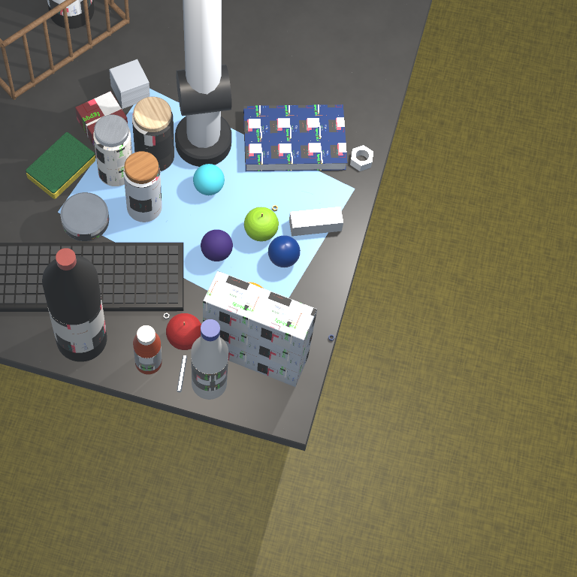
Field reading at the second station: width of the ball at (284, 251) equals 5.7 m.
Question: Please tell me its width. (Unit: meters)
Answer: 5.7 m can't be right. It looks like about 0.05 m.

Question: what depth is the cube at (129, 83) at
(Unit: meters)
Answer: 2.49 m

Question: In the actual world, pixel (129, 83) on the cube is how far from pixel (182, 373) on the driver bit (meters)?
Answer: 0.57 m

